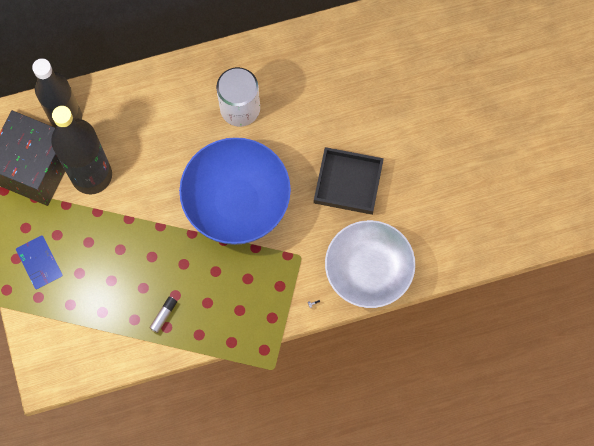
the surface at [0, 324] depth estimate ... 3.11 metres
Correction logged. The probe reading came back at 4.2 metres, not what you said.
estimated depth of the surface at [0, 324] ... 4.2 metres
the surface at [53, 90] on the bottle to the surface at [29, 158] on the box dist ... 0.18 metres
